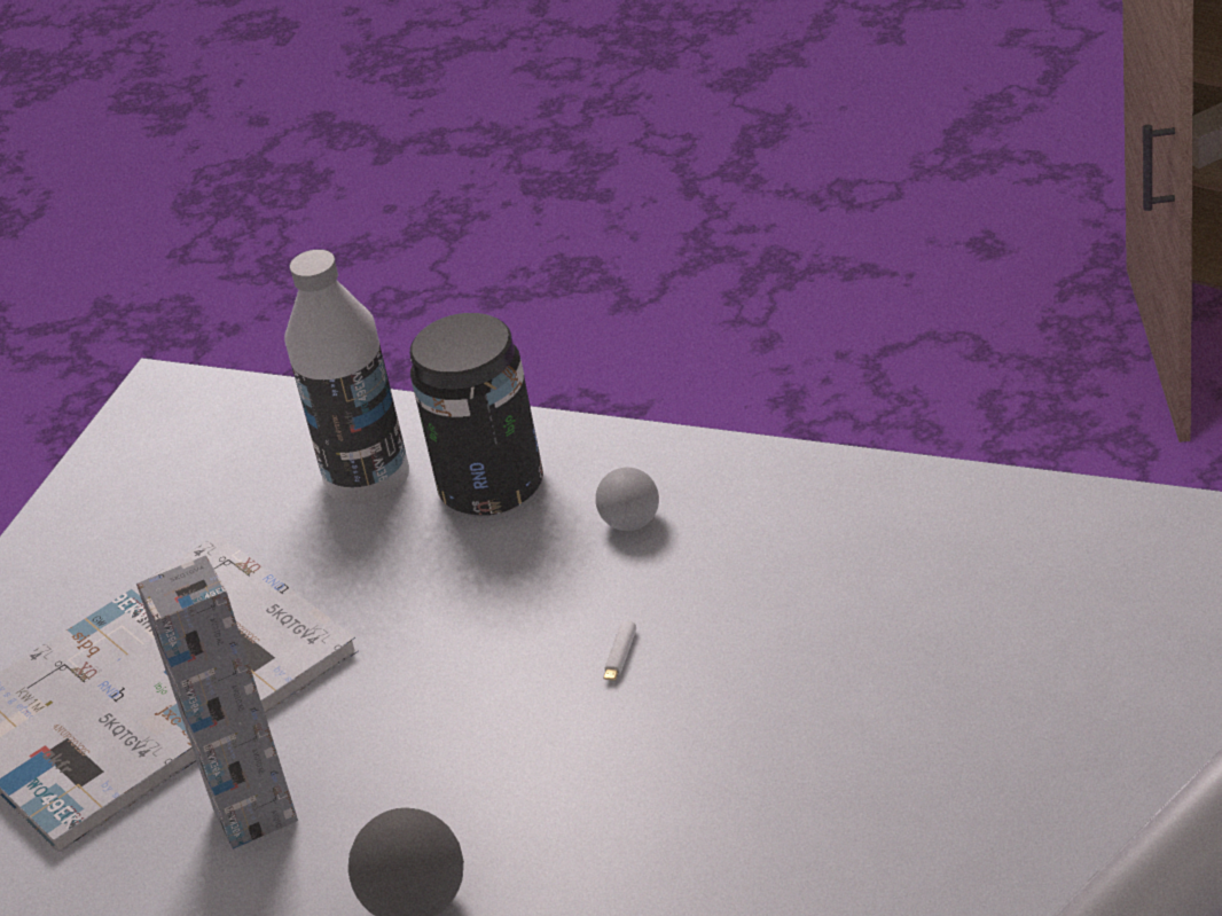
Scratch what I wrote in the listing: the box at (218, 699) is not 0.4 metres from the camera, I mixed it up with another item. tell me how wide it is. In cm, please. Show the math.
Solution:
Distance ~ 146.7 cm
Endpoints: (181, 715), (257, 689)
Size in pixels = sqrt((257 - 181)**2 + (715 - 689)**2) = 80 px
Focal length ~ 2530 px
Actual size = distance * size in pixels / focal length = 146.7 * 80 / 2530 = 4.6 cm
